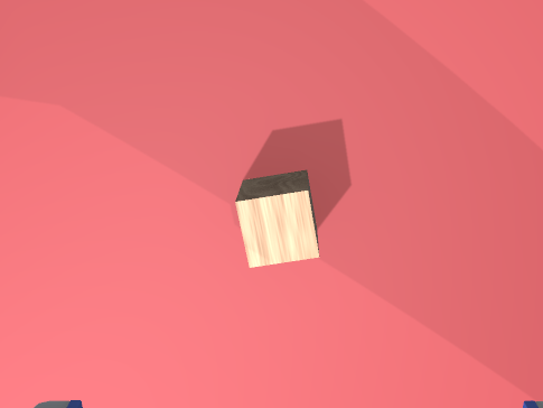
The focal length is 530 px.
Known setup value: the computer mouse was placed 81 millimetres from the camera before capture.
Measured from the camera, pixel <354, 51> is 218 millimetres away.
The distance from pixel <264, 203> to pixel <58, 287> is 120 millimetres.
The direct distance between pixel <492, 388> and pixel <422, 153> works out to 132 millimetres.
